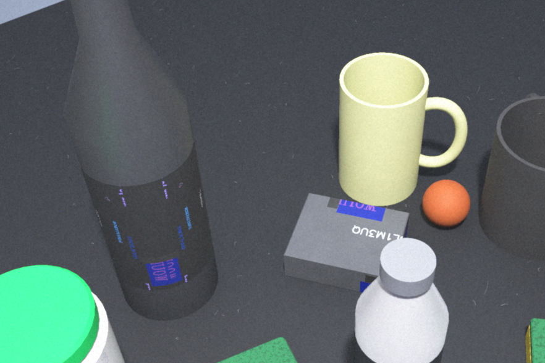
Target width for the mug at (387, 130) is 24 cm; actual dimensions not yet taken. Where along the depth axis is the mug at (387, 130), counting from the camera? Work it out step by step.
Physical size: about 10.5 cm
Opposite edges: (339, 129), (467, 130)
Apparent size = sqrt((467 - 339)^2 + (130 - 129)^2) = 128 px
Focal length: about 760 px
Distance = focal length * physical size / apparent size = 760 * 10.5 / 128 = 62.3 cm
